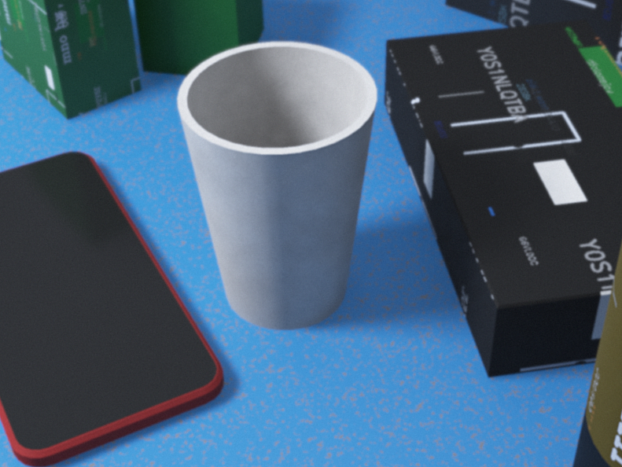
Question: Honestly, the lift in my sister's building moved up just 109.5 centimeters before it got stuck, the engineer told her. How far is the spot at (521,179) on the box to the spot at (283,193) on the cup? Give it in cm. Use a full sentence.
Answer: In the real scene, the spot at (521,179) on the box and the spot at (283,193) on the cup are separated by 10.7 centimeters, point to point.

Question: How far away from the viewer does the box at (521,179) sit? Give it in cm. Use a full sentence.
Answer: The range from the camera to the box at (521,179) is 41.6 centimeters.

